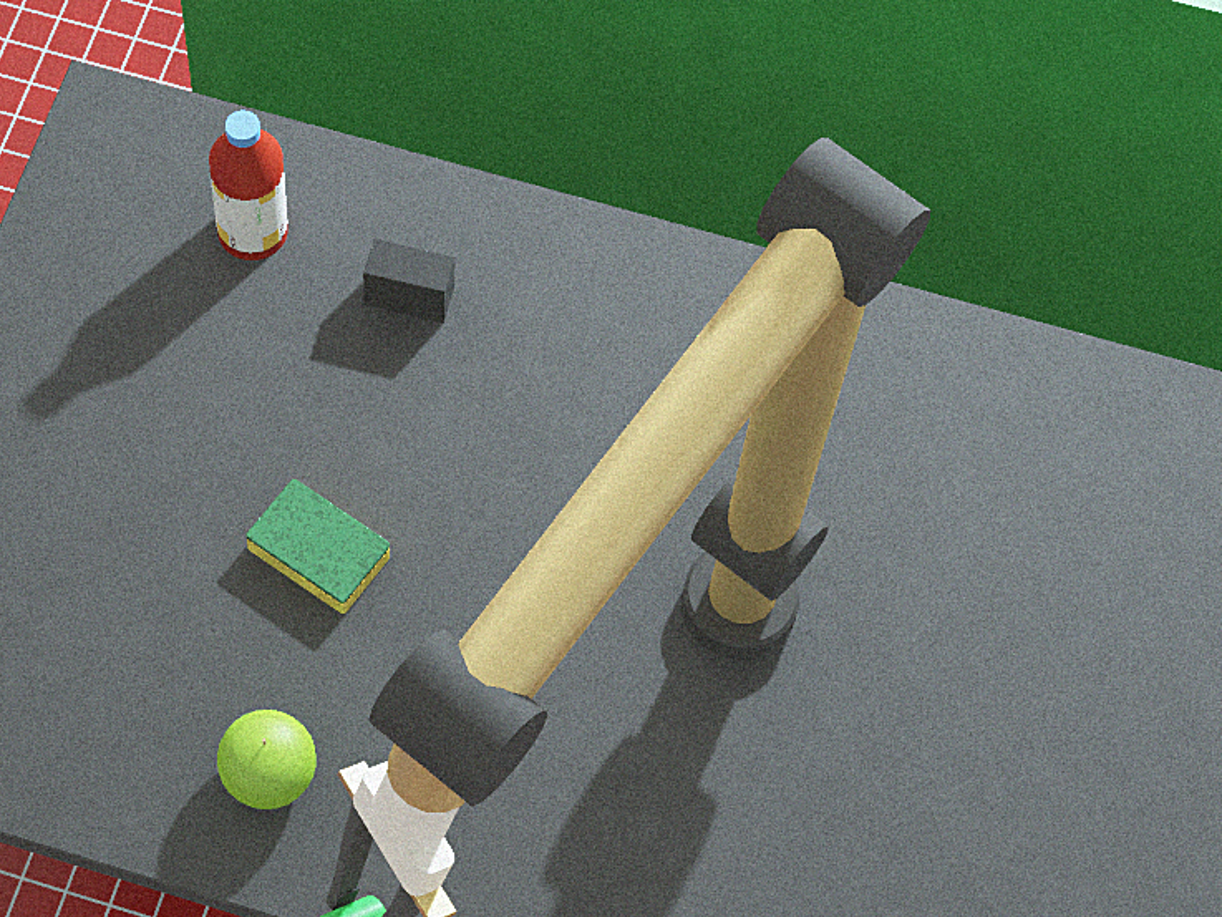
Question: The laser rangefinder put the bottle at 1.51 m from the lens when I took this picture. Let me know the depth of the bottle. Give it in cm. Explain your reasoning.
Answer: Distance = 151.0 cm (your figure)
There's nothing to calculate: the depth is 151.0 cm.
